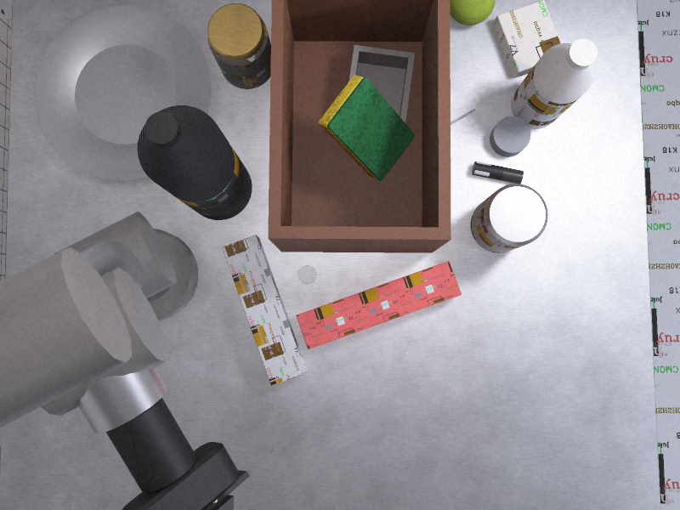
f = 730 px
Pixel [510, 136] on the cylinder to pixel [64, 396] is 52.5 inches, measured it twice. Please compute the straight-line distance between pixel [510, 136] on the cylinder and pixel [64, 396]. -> 52.5 inches
